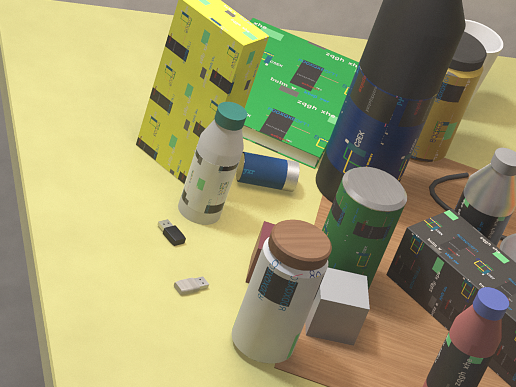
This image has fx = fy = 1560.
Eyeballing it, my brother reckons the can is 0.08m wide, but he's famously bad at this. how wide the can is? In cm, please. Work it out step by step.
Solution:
Depth ≈ 151.3 cm
Edges: (330, 210), (391, 237)
Span in pixels = √((391 - 330)² + (237 - 210)²) = 67 px
Real span = depth · span in pixels / focal length = 151.3 · 67 / 1560 = 6.5 cm
